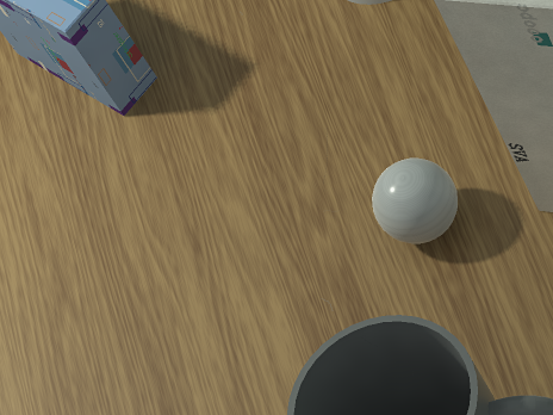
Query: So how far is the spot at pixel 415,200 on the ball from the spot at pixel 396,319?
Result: 12.5 centimeters
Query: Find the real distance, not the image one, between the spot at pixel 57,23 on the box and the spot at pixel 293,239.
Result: 15.9 centimeters
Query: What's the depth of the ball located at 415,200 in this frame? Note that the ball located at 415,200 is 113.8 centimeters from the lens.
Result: 113.8 centimeters
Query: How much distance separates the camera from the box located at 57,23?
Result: 121.9 centimeters
